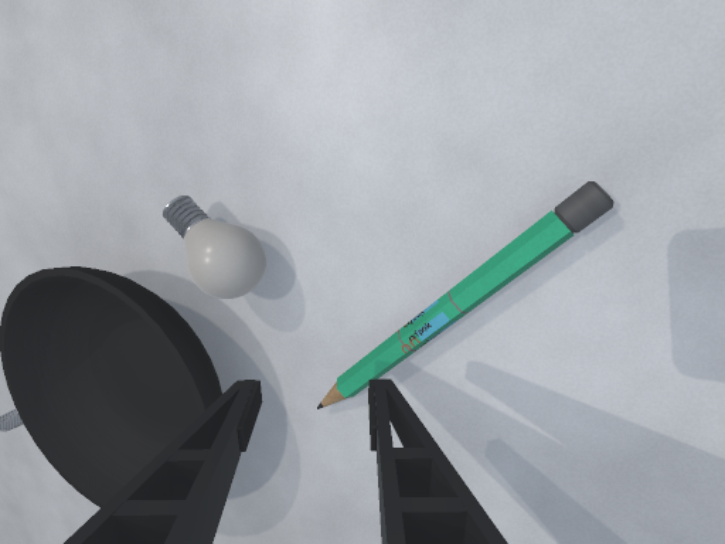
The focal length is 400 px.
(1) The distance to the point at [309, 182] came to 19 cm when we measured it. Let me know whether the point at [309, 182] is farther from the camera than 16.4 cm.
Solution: Yes
